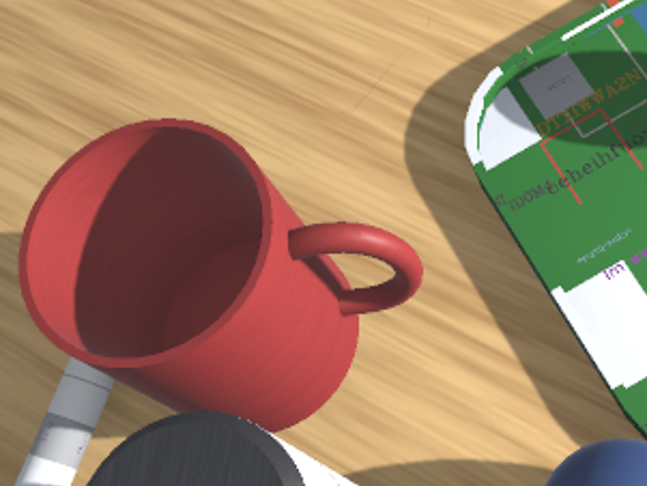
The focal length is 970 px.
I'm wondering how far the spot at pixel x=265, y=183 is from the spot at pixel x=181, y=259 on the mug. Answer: 10.4 cm
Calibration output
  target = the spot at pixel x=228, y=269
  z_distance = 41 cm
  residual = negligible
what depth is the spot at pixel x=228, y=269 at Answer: 41 cm
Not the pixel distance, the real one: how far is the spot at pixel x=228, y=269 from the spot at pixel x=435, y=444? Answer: 11.4 cm
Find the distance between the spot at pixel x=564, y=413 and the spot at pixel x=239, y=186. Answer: 14.4 cm
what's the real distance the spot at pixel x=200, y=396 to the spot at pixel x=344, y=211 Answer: 11.3 cm
